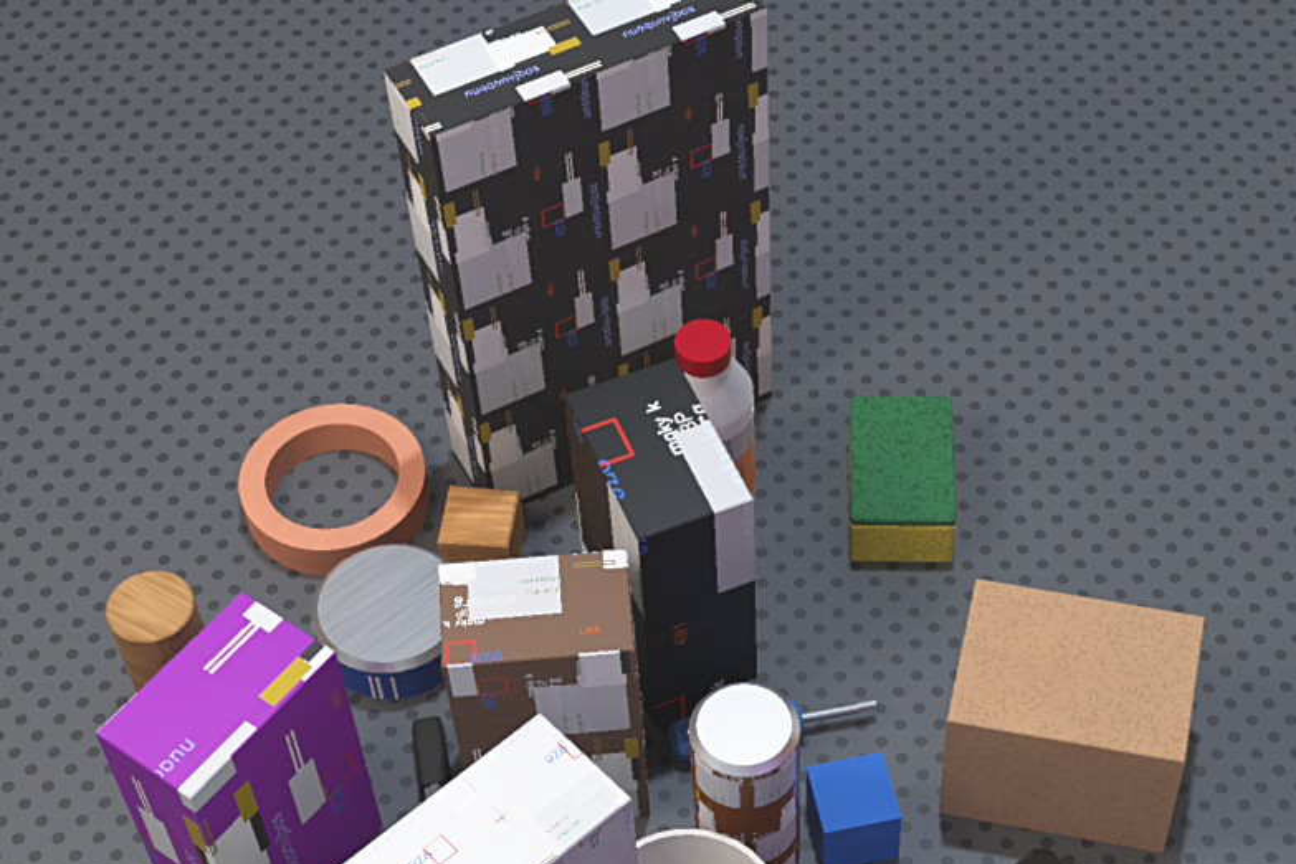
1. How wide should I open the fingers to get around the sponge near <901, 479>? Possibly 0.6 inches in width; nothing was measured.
About 2.3 inches across.
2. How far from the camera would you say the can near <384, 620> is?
About 52.7 inches from the camera.
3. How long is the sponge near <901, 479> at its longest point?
It's 3.8 inches long.
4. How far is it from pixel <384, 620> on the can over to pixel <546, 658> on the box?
About 7.5 inches, straight-line.
